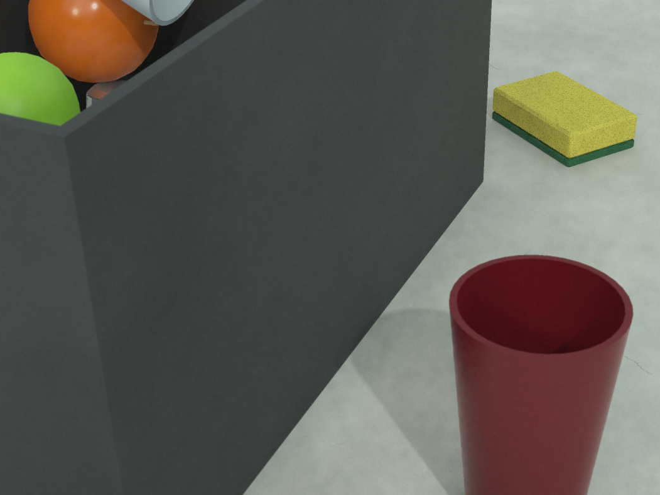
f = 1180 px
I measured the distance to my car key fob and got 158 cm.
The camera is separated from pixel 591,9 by 103 cm.
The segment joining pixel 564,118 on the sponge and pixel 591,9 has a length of 27 cm.
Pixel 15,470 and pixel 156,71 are 17 cm apart.
